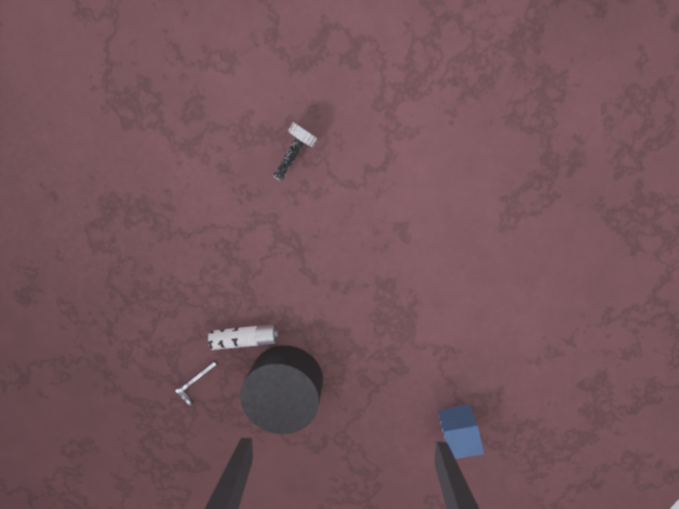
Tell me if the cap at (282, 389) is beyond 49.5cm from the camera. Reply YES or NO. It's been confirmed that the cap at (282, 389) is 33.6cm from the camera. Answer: NO
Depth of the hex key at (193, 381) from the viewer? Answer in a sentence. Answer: The depth is 37.4cm.
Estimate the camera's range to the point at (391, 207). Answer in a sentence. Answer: It's 32.5cm away.
